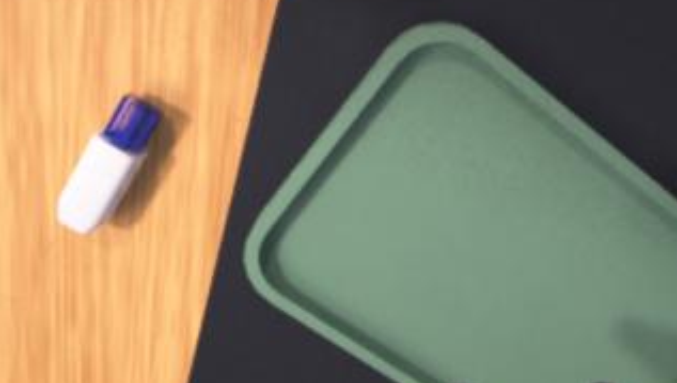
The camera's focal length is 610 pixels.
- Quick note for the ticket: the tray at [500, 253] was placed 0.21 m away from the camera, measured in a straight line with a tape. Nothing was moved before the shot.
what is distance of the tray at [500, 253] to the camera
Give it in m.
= 0.21
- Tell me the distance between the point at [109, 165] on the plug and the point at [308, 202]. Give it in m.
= 0.062
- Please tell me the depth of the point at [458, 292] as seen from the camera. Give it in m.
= 0.217
